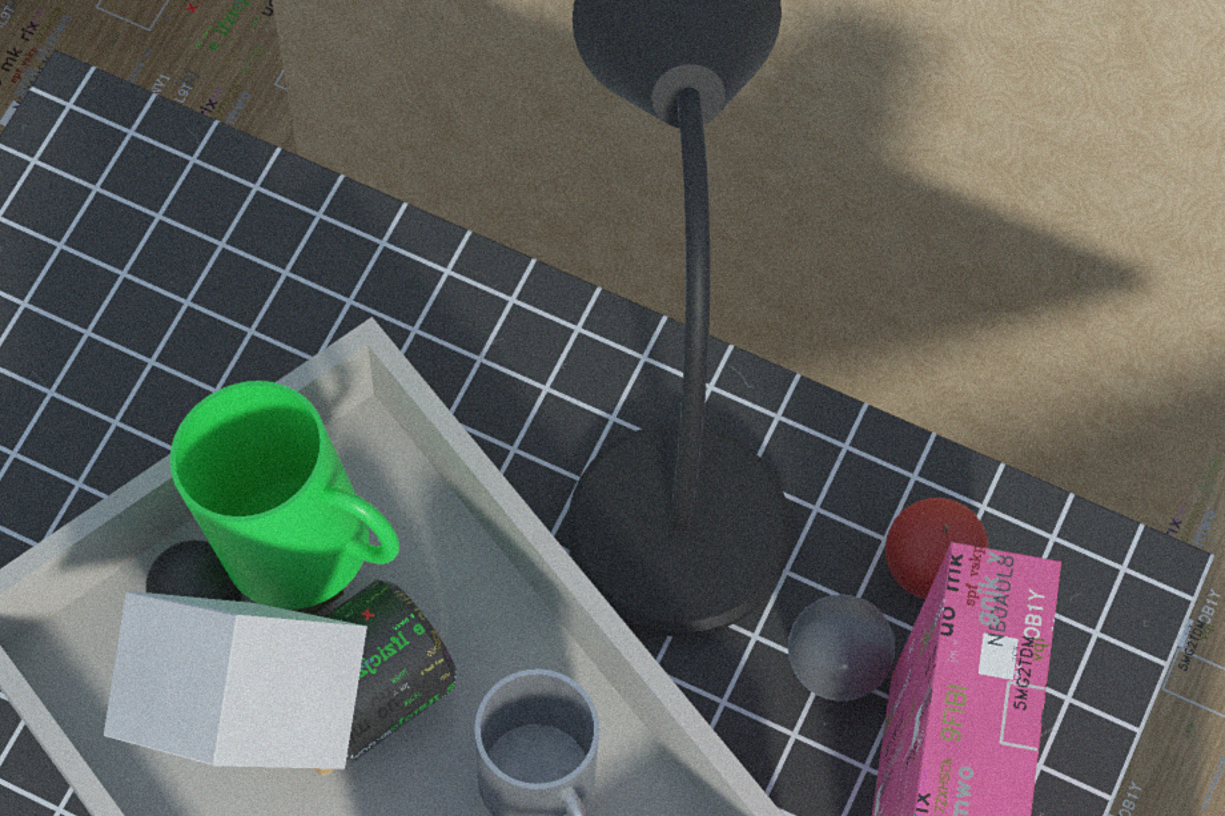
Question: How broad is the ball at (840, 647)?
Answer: 6 cm

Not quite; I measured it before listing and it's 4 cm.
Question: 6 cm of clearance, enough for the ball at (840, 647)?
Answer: Yes

